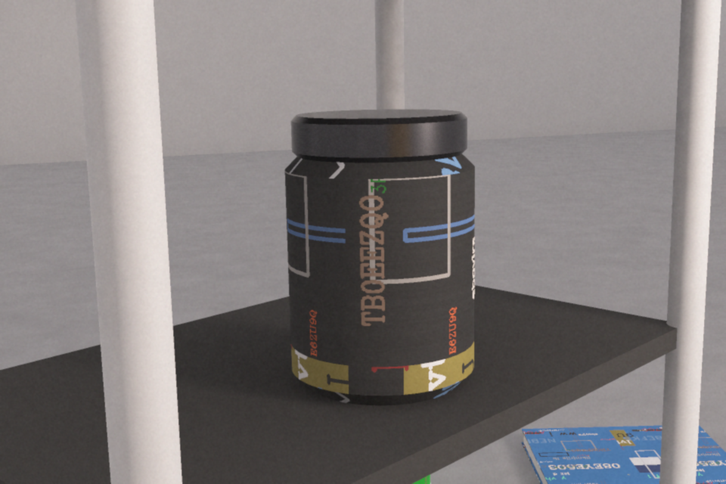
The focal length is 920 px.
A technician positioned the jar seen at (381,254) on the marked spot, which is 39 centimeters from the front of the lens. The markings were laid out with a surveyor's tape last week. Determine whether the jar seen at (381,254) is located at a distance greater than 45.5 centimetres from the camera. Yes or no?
no
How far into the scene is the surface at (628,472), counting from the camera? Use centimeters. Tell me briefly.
The camera is 81.7 centimetres from the surface at (628,472).
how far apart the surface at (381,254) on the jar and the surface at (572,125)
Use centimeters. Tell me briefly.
444.9 centimetres
